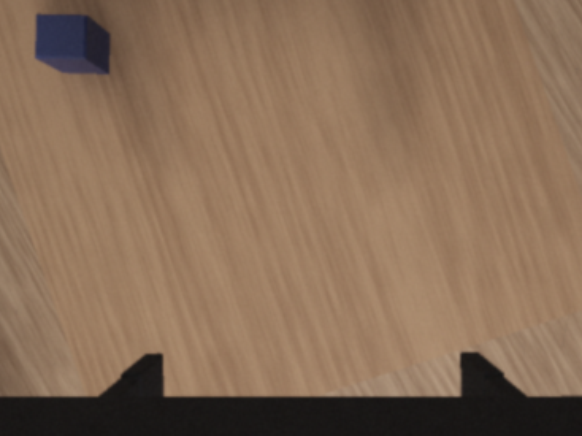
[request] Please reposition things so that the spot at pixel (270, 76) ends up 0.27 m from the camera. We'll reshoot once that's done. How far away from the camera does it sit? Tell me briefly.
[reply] Estimated at 0.234 m.
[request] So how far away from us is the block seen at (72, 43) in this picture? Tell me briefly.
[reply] Roughly 0.216 m.
